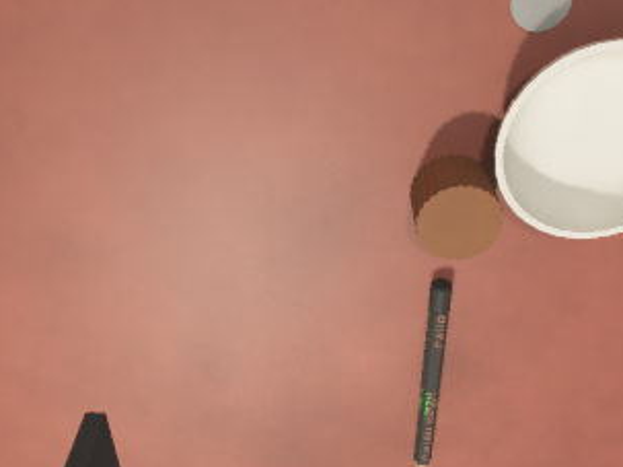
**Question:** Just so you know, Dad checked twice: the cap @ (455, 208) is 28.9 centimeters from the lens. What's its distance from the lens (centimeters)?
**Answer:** 28.9

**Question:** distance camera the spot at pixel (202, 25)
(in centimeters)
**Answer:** 27.9

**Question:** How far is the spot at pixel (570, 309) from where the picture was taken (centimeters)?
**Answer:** 35.1

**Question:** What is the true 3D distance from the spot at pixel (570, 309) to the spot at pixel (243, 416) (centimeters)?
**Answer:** 18.4

